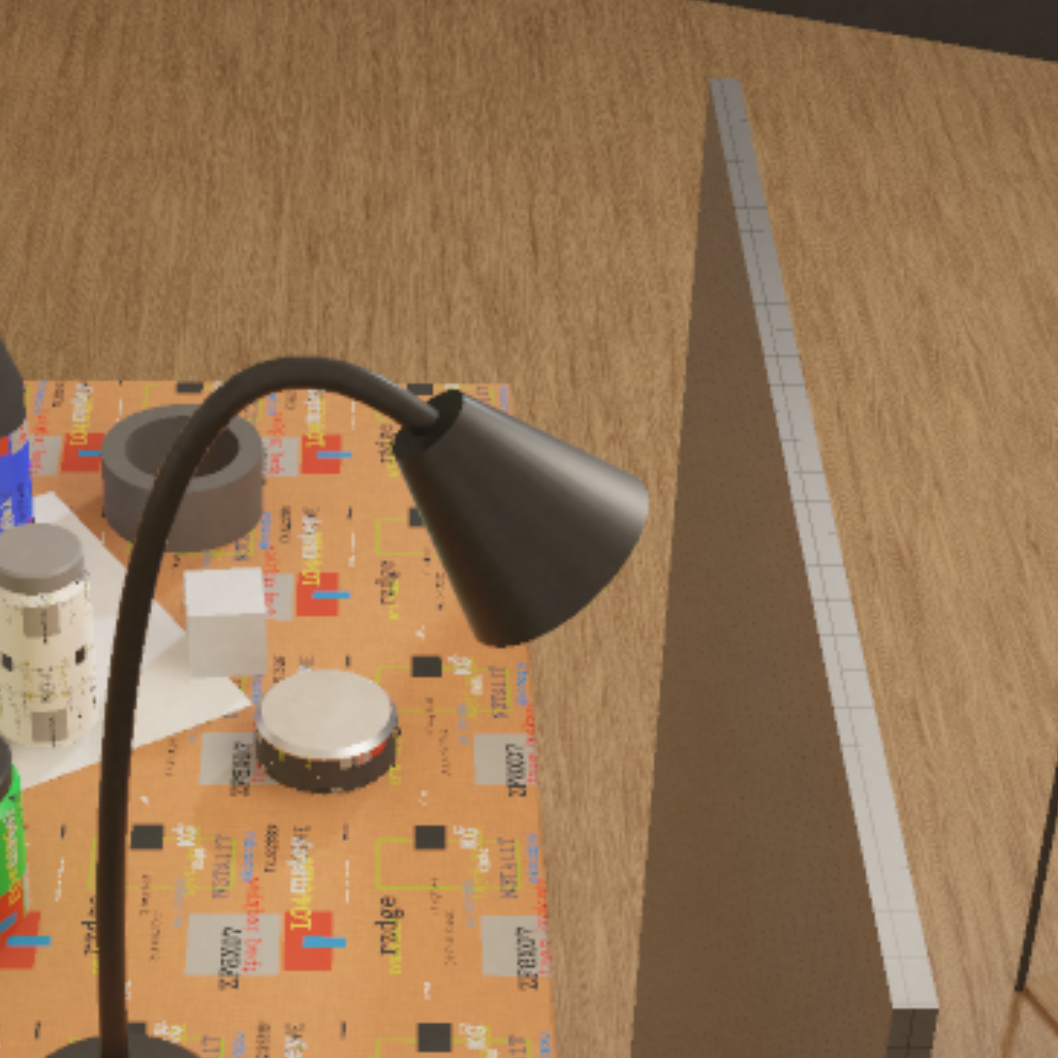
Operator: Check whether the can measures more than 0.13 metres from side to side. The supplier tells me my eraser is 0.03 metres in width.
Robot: Nope
